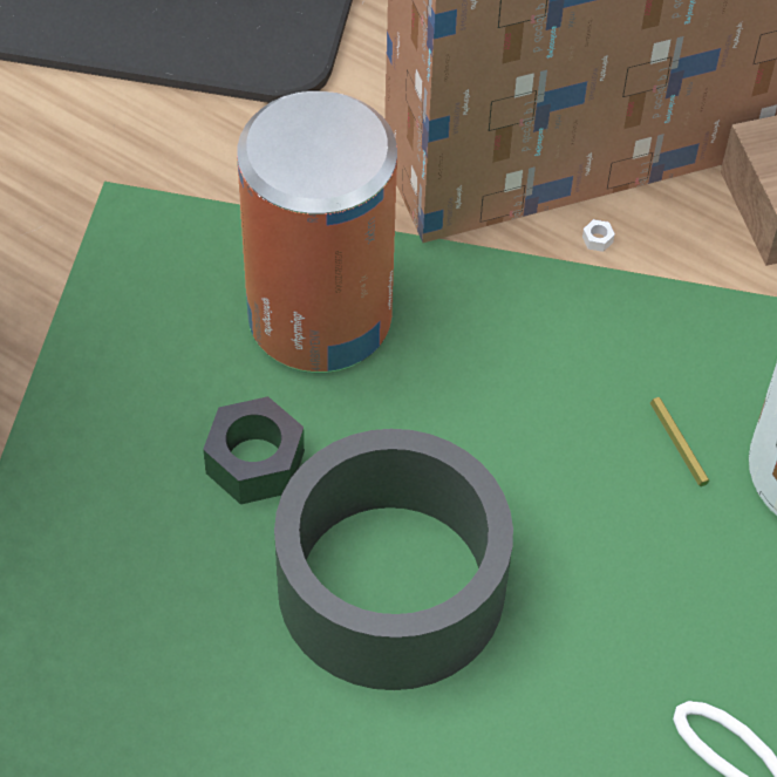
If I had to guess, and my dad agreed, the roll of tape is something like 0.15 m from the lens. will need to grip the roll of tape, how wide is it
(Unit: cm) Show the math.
Distance ≈ 77.8 cm
Opposite edges: (275, 559), (510, 559)
Size in the image = 510 - 275 = 235 px
Focal length ≈ 1960 px
Actual size = distance · size in the image / focal length = 77.8 · 235 / 1960 = 9.3 cm
